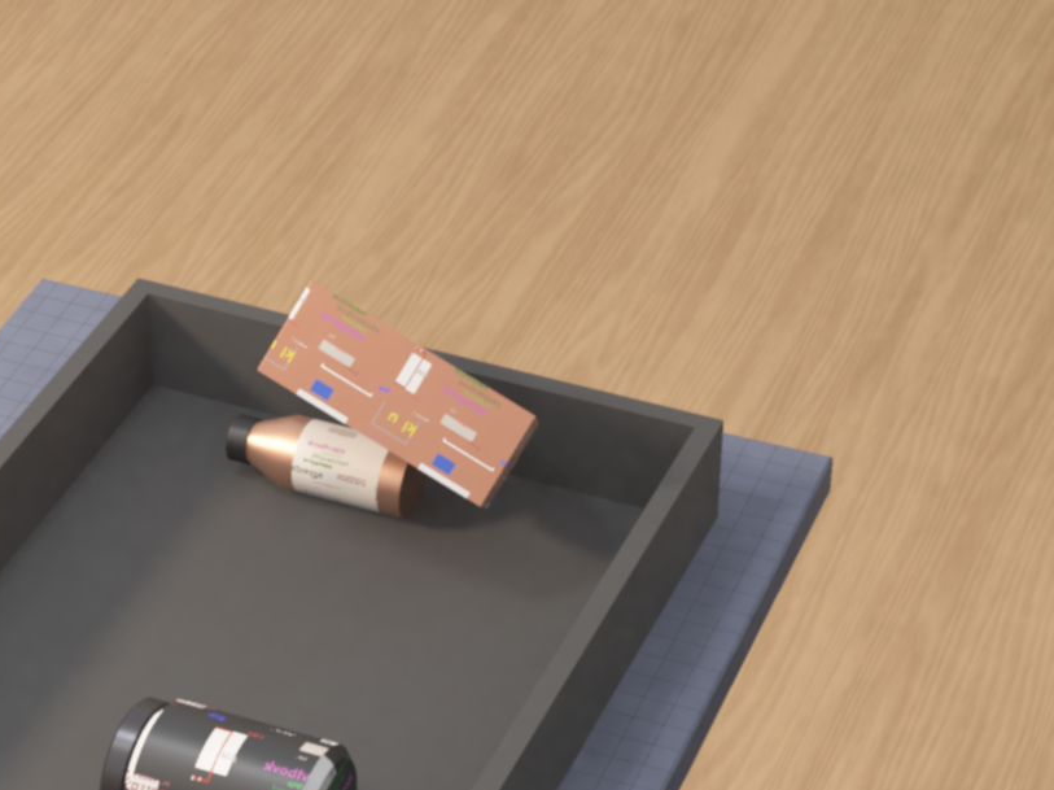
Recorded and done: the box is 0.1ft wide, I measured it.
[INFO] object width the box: 0.1ft
